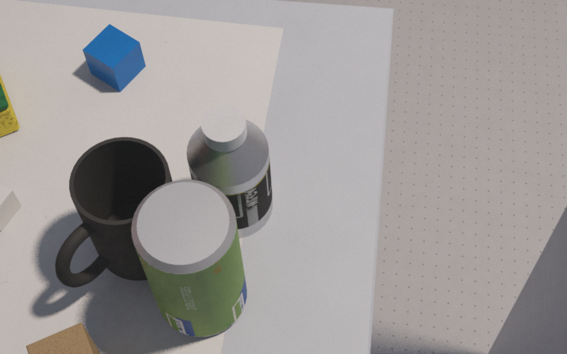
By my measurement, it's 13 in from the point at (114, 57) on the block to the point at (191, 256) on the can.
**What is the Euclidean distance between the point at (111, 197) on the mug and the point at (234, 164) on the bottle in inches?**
6.3 in

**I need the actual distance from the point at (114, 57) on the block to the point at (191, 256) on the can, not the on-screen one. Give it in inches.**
13 in

